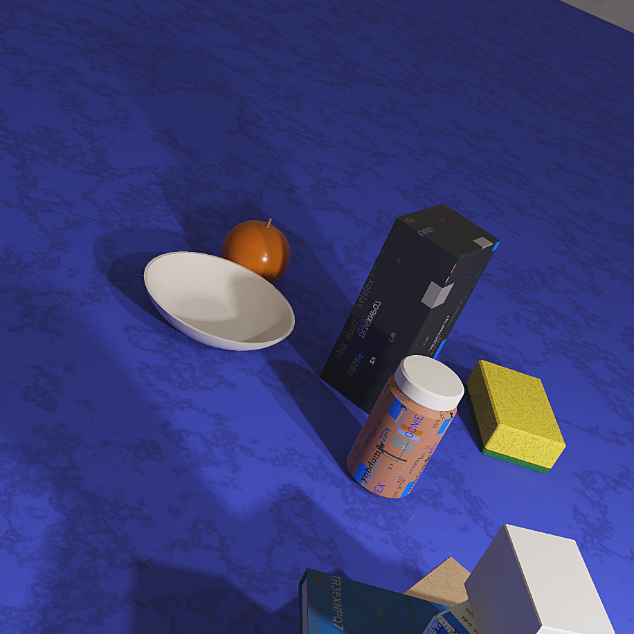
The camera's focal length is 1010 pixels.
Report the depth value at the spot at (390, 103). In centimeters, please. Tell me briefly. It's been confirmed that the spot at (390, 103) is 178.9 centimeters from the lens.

178.9 centimeters, as you mentioned.

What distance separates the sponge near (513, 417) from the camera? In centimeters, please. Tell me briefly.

Depth: 95 centimeters.

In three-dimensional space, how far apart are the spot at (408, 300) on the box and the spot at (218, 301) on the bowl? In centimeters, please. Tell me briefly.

20.6 centimeters

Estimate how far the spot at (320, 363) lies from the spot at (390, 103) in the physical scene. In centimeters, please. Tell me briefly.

92.9 centimeters

